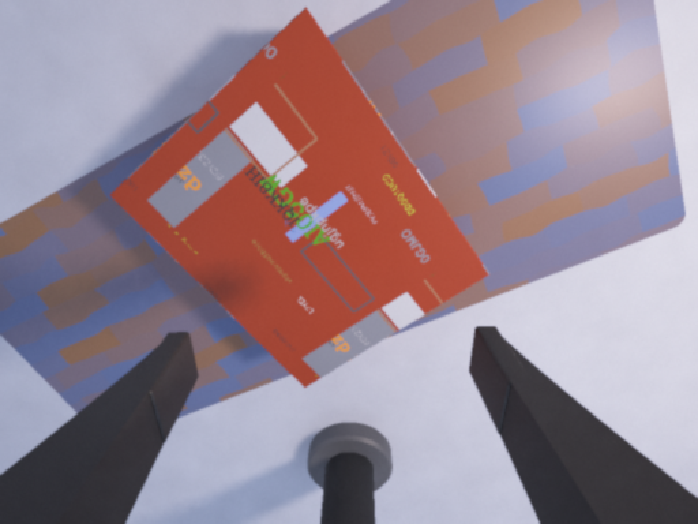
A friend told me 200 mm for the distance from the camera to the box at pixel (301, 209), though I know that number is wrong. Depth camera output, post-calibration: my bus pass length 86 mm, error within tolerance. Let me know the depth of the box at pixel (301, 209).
Its depth is about 235 mm.
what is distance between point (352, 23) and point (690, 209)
Roughly 296 mm in a straight line.
